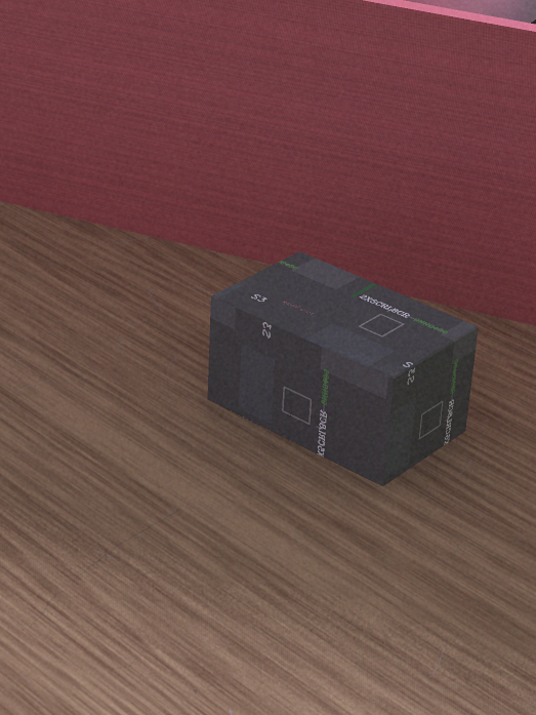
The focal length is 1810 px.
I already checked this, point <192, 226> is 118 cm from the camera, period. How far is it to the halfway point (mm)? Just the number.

590

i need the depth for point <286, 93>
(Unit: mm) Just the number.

1109

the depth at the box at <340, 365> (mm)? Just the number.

942

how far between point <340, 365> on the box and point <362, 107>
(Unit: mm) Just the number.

217

